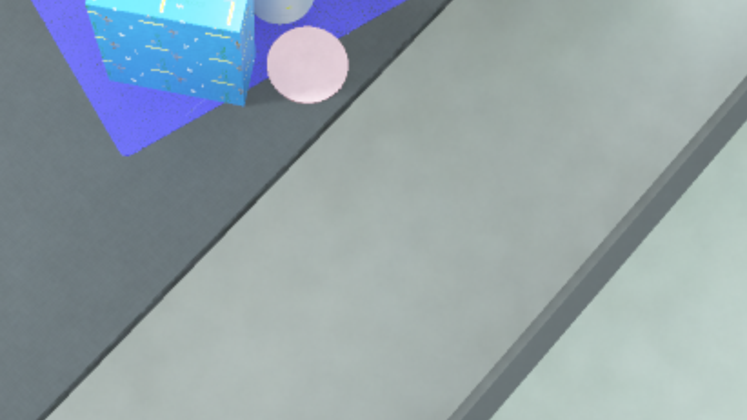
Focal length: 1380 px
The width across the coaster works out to 0.09 m.
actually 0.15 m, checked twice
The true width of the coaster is 0.15 m.
